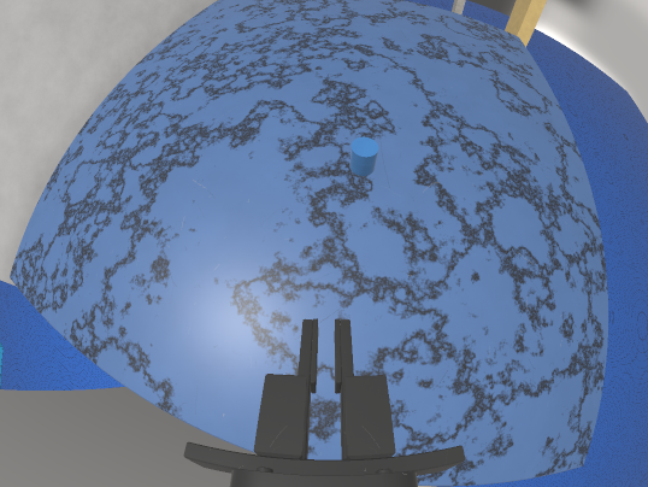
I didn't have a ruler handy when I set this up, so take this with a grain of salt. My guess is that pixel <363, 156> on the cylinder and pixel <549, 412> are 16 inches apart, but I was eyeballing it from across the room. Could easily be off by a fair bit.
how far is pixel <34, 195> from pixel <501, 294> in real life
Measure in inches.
27
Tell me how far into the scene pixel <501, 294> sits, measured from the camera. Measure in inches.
7.9
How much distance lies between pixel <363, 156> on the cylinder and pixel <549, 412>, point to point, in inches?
12
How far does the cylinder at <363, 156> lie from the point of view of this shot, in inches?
8.7
